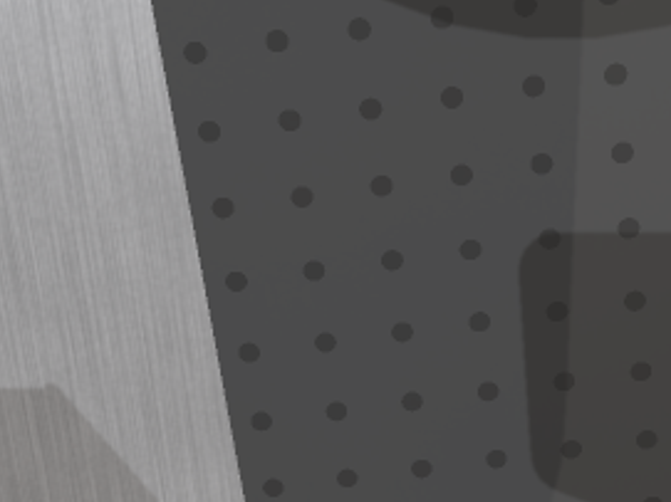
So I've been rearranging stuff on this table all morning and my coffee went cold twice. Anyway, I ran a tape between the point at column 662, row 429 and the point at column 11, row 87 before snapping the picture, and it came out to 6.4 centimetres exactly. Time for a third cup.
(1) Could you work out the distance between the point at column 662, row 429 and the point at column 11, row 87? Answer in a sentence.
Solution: The point at column 662, row 429 and the point at column 11, row 87 are 6.4 centimetres apart.
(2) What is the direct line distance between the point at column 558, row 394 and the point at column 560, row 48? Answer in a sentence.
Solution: Measured in 3D, the distance from the point at column 558, row 394 to the point at column 560, row 48 is 3.1 centimetres.
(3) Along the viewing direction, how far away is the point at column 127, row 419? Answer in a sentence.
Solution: Measured from the camera, the point at column 127, row 419 is 12.5 centimetres away.
